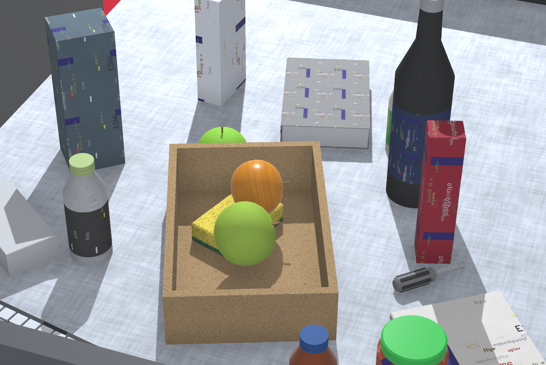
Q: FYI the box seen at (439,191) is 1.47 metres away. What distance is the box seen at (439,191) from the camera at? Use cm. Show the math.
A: Depth ≈ 147.0 cm (given)
Answer: 147.0 cm
